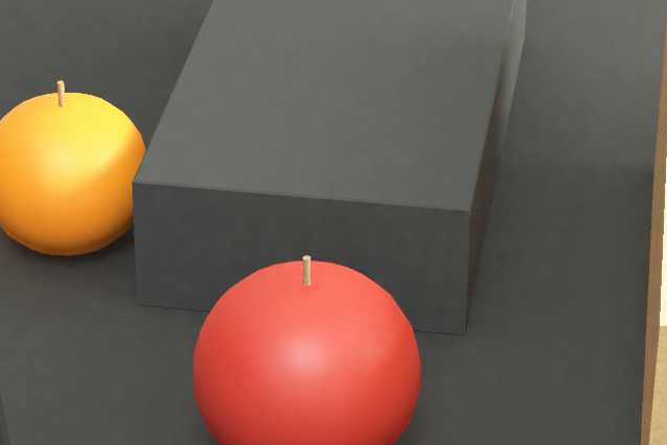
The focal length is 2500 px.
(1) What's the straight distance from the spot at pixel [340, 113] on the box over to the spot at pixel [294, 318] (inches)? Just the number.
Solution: 6.4
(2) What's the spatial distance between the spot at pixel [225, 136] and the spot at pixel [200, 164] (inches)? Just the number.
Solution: 0.9
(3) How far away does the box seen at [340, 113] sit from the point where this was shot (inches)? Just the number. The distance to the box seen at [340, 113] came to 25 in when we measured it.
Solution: 25
